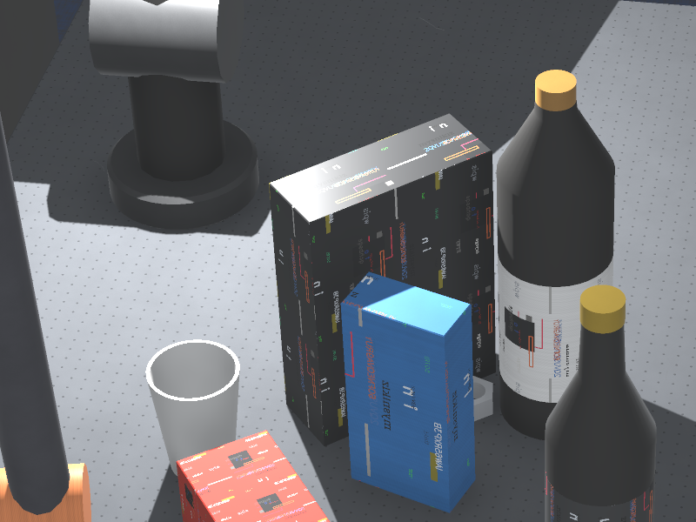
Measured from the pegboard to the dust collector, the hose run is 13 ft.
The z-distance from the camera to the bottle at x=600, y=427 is 5.9 ft.
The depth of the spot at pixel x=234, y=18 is 7.5 ft.
